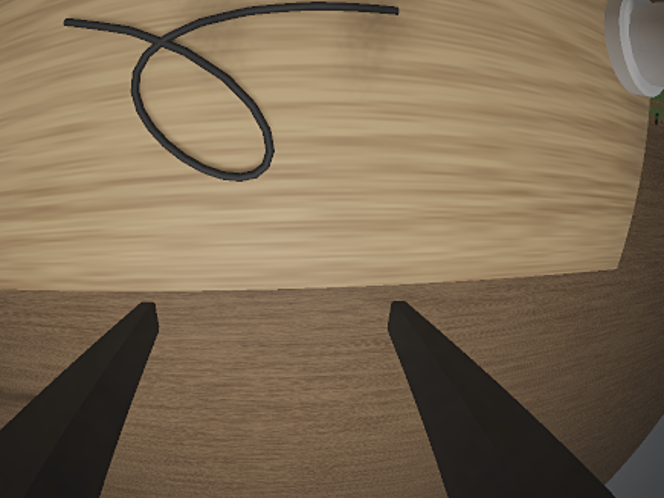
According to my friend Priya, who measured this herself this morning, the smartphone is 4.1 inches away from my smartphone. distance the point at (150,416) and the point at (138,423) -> Somewhere around 4.2 inches.
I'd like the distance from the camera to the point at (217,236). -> 8.4 inches or so.
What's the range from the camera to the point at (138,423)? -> 53.1 inches from the camera.
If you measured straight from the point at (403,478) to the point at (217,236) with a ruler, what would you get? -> Estimated: 86.3 inches.
